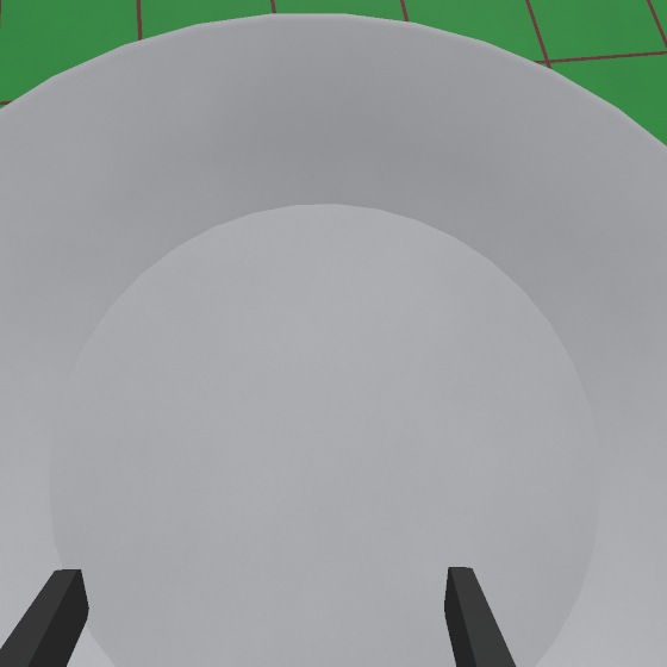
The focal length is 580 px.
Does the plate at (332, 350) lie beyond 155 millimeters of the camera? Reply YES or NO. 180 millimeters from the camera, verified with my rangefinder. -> YES
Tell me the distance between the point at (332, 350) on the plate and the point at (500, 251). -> It comes to 66 millimeters.
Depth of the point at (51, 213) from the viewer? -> It's 178 millimeters away.
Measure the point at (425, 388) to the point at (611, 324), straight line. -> Straight line: 63 millimeters.
